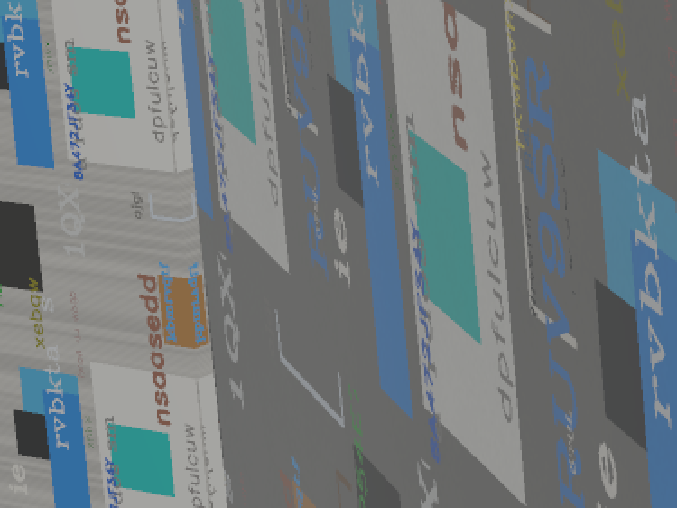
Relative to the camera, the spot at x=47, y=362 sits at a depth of 23.7 inches.
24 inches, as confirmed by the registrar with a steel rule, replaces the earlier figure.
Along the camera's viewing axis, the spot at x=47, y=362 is 24 inches out.
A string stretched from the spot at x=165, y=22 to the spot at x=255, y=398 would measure 3.3 inches.
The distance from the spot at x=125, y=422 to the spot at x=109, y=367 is 0.3 inches.
